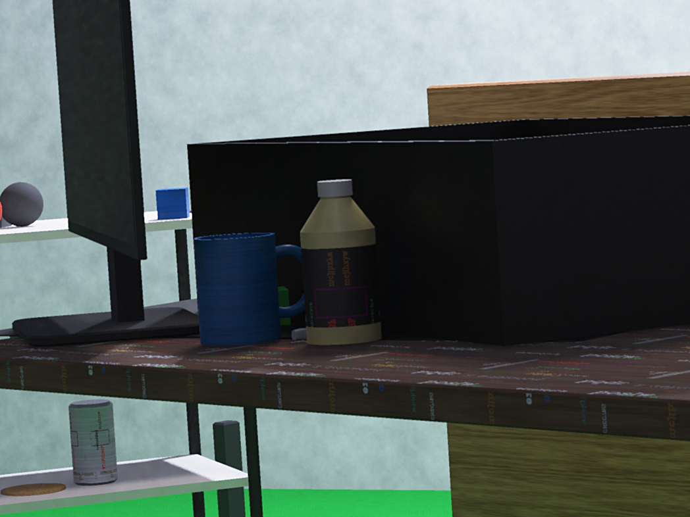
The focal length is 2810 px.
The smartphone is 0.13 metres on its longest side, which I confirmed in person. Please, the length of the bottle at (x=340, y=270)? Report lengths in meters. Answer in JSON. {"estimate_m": 0.14}
